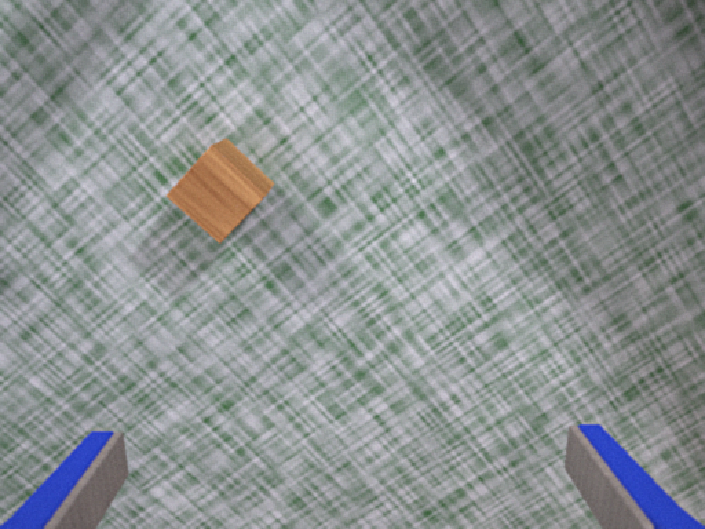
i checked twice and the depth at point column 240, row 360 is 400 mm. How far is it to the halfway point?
200 mm
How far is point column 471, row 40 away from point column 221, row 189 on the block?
around 183 mm
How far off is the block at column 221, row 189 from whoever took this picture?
around 314 mm
